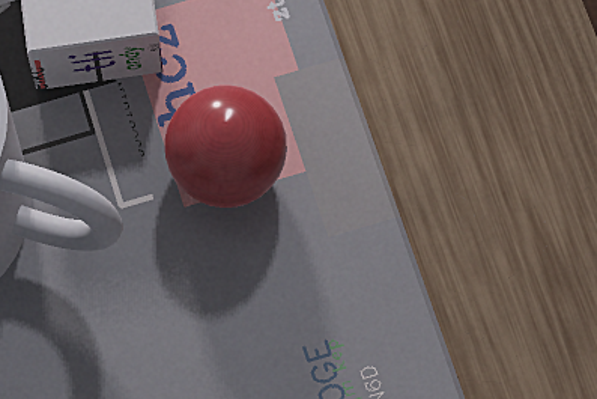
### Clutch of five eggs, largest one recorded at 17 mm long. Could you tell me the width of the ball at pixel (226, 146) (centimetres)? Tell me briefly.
About 3.9 centimeters.

